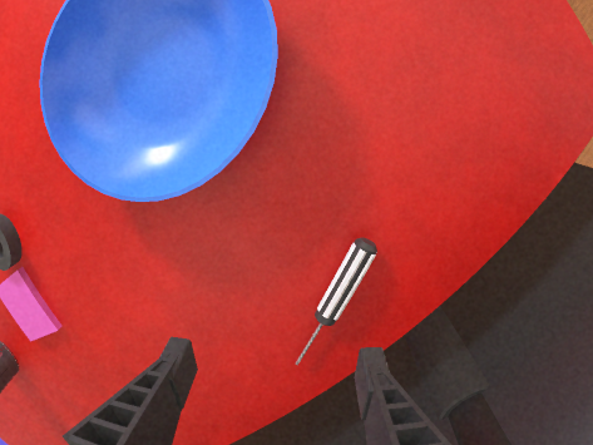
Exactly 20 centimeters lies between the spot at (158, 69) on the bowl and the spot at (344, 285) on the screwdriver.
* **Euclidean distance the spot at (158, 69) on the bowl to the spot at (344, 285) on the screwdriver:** 20 centimeters
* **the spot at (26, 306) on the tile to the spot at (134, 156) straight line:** 24.7 centimeters
